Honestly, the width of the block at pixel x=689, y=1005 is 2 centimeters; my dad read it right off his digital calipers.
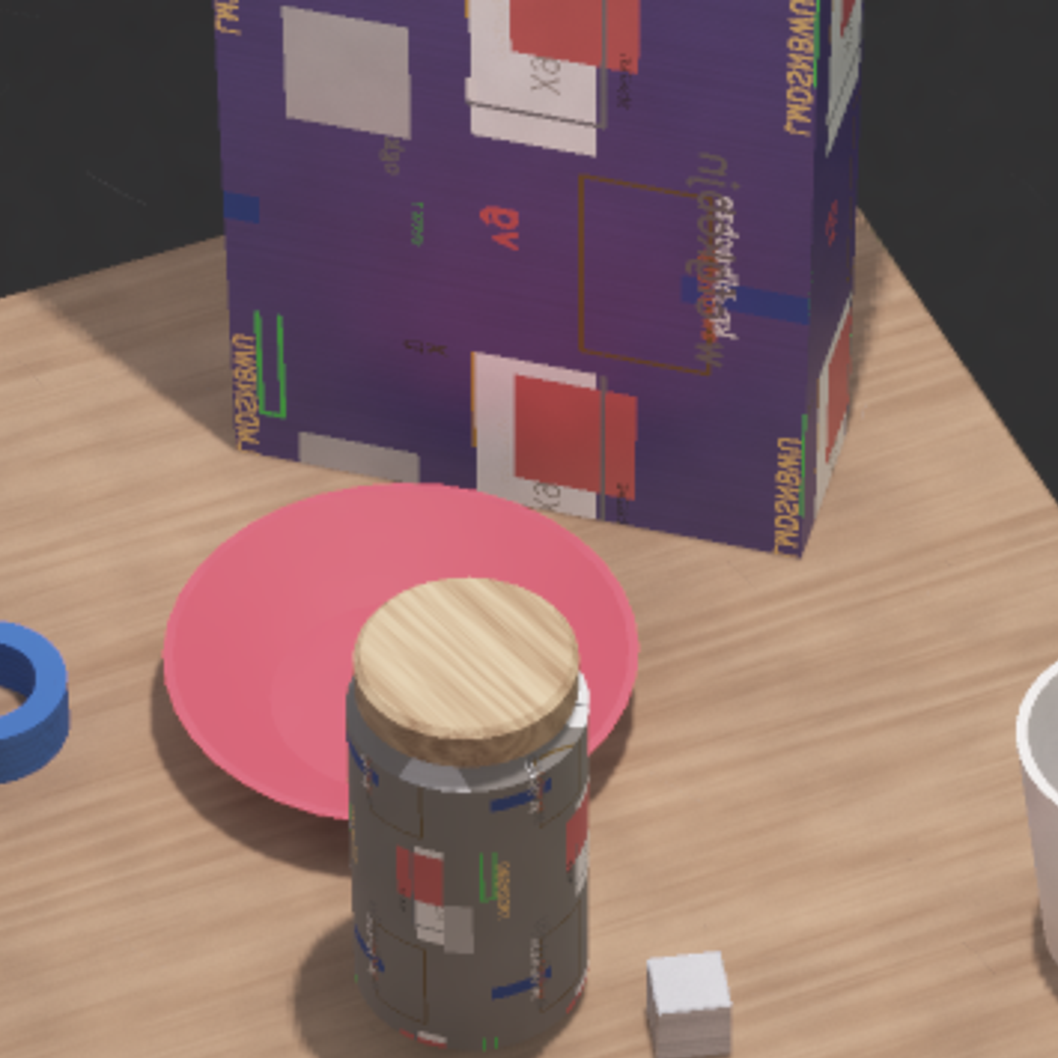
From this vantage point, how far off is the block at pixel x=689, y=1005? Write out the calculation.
Physical size = 2.0 cm (your figure)
Opposite edges: (647, 1010), (727, 1001)
Apparent size = sqrt((727 - 647)^2 + (1010 - 1001)^2) = 81 px
Focal length ≈ 6980 px
Distance = focal length * physical size / apparent size = 6980 * 2.0 / 81 = 172.3 cm
